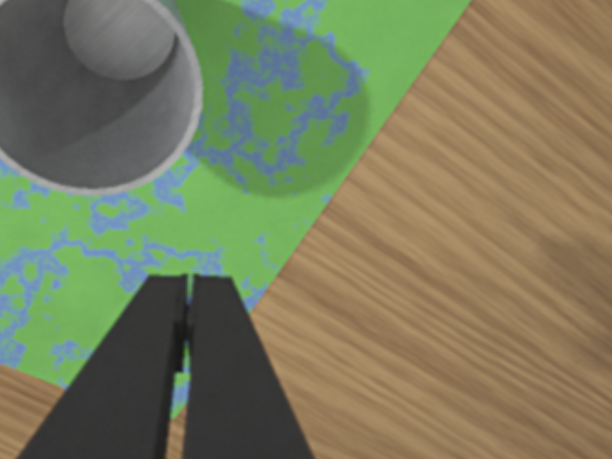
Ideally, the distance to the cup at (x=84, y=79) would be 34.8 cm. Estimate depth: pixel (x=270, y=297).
42.6 cm
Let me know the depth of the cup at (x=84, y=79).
31.6 cm
